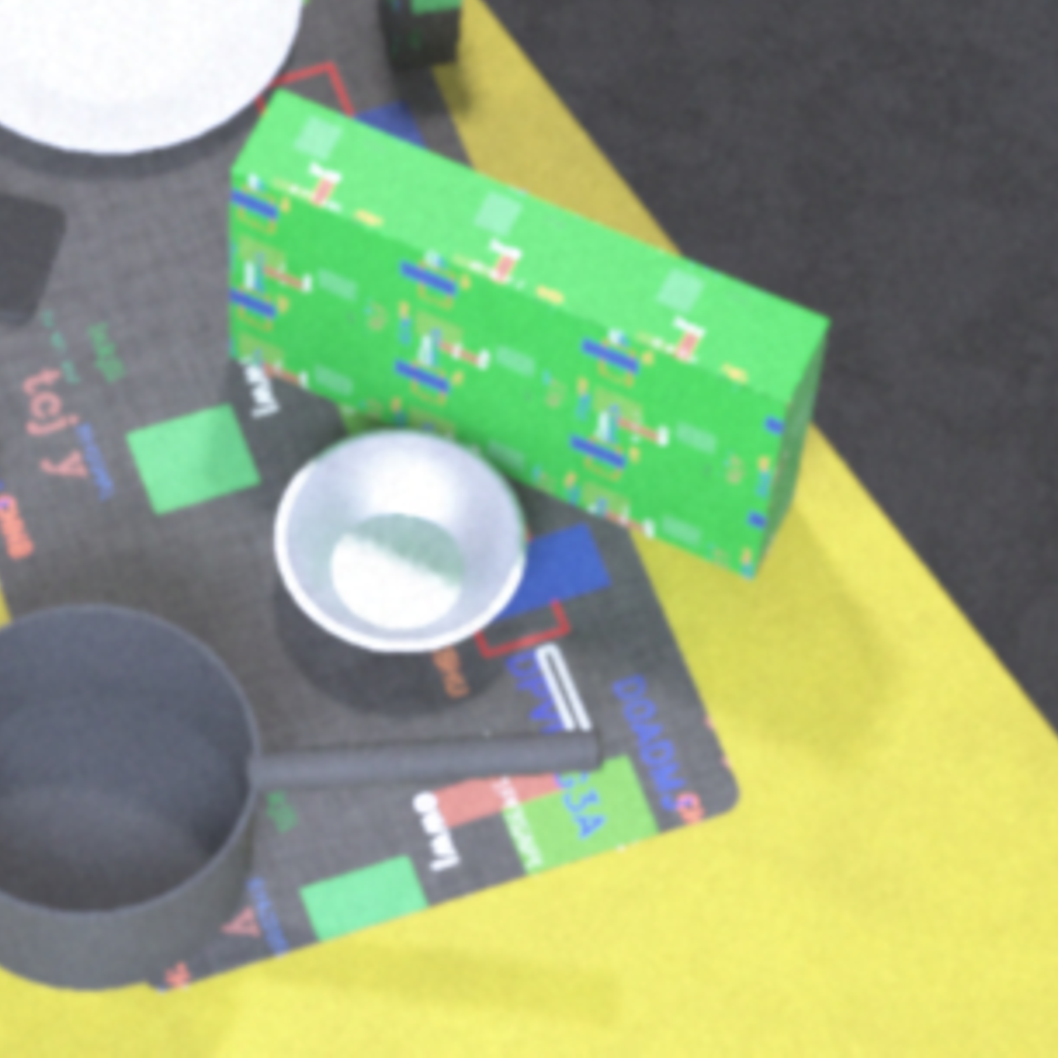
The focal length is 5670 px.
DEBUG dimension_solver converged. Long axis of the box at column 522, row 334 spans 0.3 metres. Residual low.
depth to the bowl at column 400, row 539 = 2.8 metres
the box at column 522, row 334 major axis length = 0.3 metres
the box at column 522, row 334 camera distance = 2.7 metres
